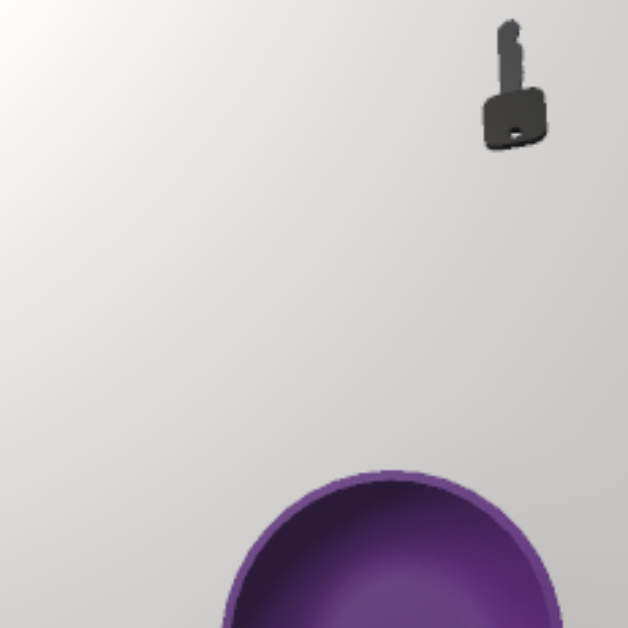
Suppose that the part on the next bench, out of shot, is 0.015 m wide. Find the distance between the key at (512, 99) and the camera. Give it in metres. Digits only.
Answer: 0.303
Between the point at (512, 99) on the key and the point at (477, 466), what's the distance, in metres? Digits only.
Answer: 0.132
